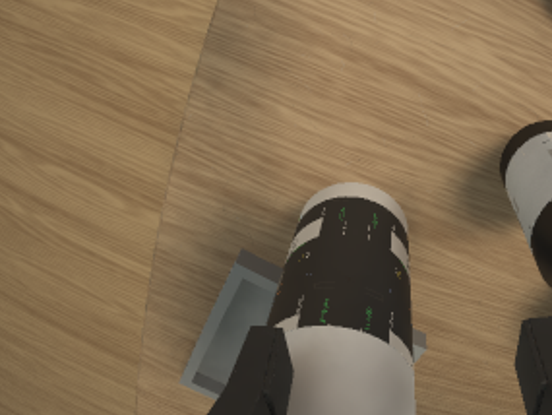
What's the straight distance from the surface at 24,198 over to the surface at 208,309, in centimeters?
113.9
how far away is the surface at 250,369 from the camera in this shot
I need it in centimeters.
12.2
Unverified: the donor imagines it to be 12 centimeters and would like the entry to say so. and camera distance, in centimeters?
12.2
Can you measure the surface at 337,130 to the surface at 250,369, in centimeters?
14.1
